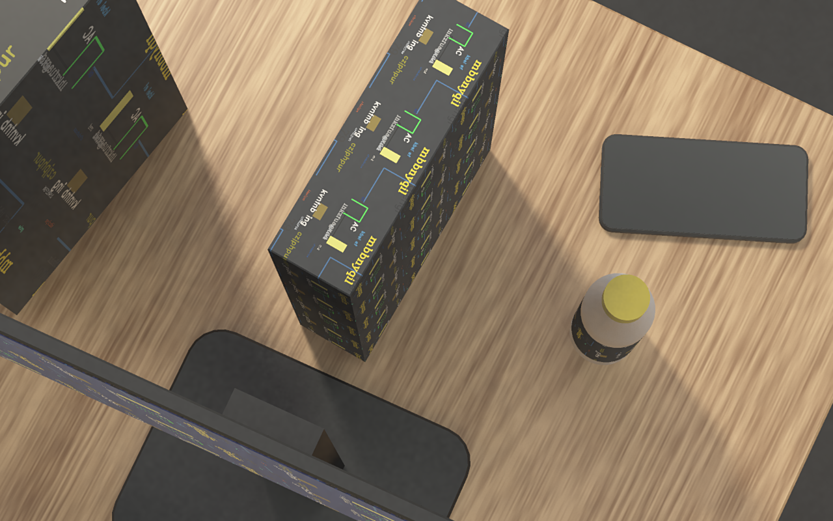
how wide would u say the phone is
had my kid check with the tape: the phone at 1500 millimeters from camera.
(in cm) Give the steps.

Distance: about 150.0 cm (your figure)
Opposite edges: (701, 238), (707, 139)
Apparent size = sqrt((707 - 701)^2 + (238 - 139)^2) = 99 px
Focal length: about 1720 px
Actual size = distance * apparent size / focal length = 150.0 * 99 / 1720 = 8.6 cm
